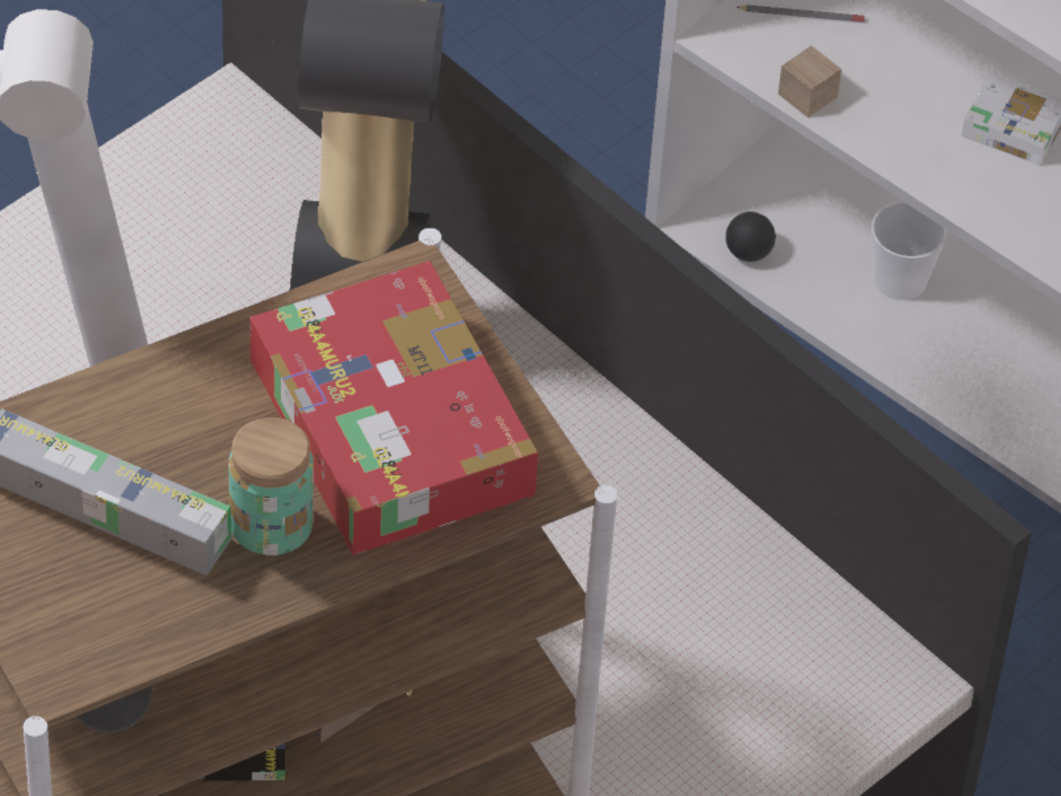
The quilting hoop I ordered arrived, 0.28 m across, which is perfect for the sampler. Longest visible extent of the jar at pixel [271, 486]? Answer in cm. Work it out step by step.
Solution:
Depth ≈ 341.8 cm
Endpoints: (271, 418), (271, 554)
Span in pixels = 554 − 418 = 136 px
Focal length ≈ 4550 px
Actual span = depth × span in pixels ÷ focal length = 341.8 × 136 ÷ 4550 = 10.2 cm
